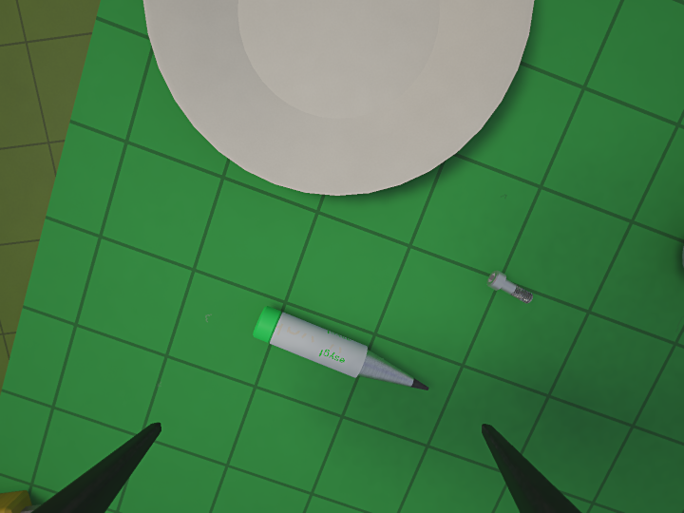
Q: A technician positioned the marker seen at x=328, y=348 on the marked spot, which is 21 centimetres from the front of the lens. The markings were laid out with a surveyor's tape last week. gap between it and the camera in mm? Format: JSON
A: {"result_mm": 210}
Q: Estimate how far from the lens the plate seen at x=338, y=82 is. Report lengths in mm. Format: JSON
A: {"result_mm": 202}
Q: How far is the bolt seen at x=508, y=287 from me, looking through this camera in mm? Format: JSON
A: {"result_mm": 213}
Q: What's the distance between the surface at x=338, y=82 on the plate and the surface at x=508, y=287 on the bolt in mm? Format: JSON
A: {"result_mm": 129}
